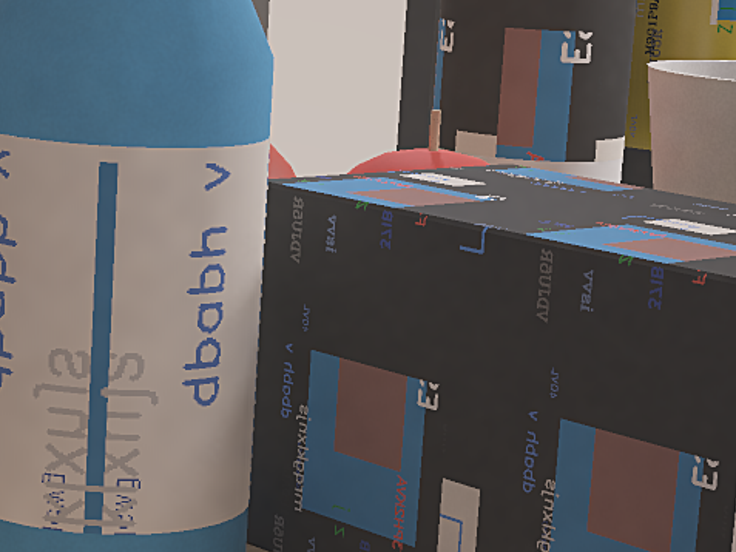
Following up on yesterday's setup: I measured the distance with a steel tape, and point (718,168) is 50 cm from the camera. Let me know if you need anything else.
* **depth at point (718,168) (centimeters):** 50
